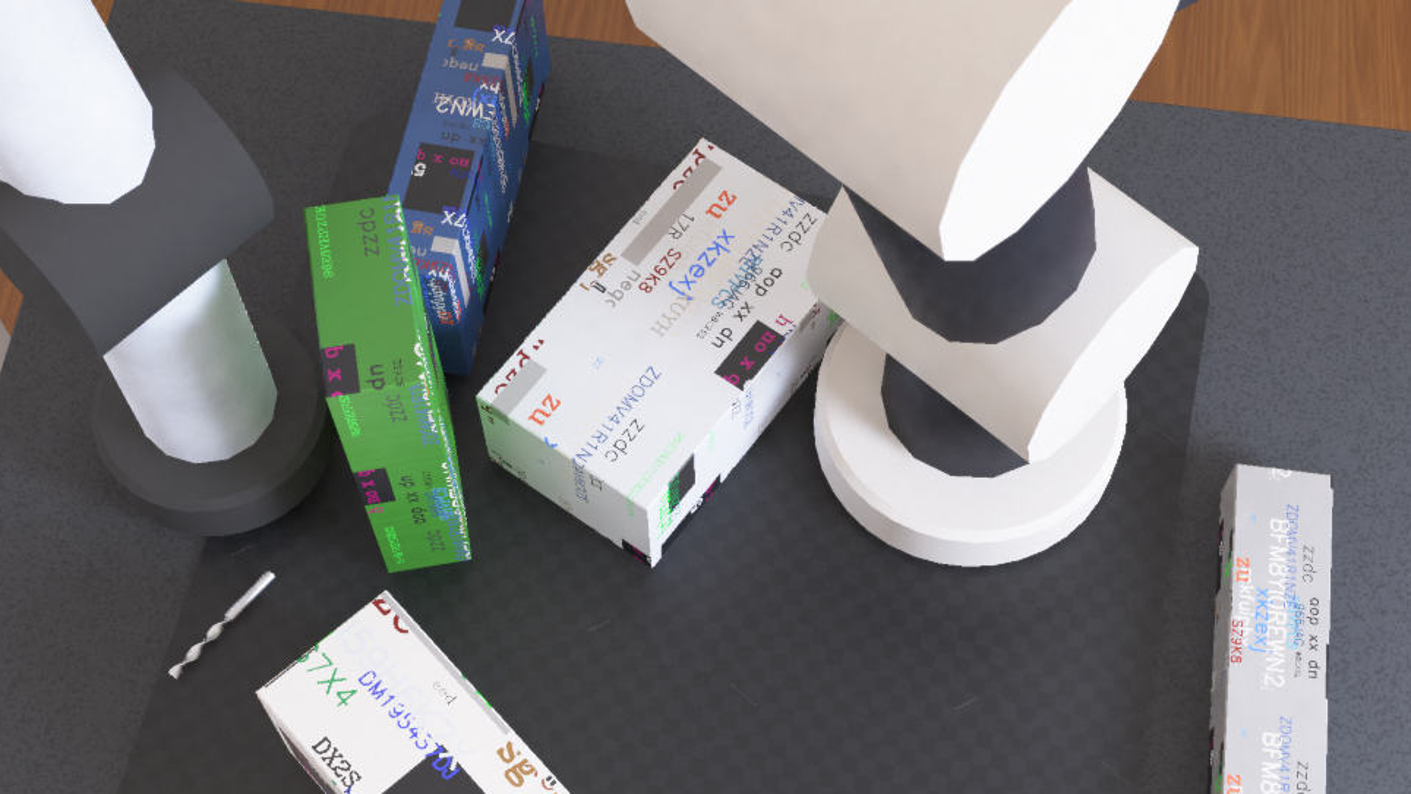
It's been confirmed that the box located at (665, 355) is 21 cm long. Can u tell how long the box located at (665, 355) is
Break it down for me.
True size = 21.0 cm, as given
There's nothing to calculate: the length is 21.0 cm.
